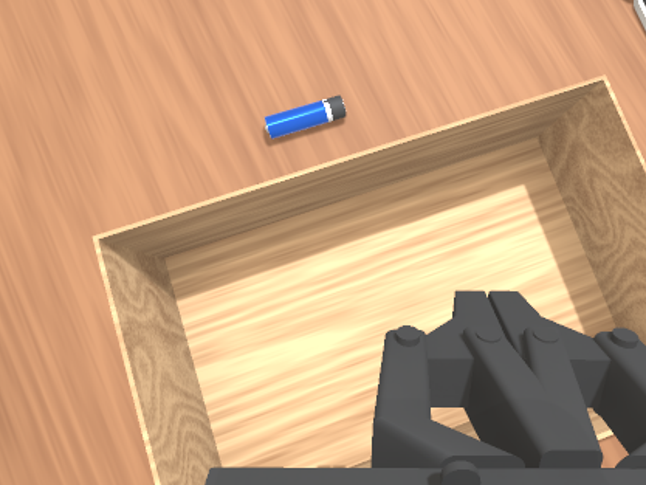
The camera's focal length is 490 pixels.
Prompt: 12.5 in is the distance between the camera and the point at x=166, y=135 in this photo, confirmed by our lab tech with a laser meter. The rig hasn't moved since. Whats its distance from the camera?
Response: 12.5 in

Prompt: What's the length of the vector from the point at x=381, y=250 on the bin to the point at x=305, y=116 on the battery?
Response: approx. 3.7 in

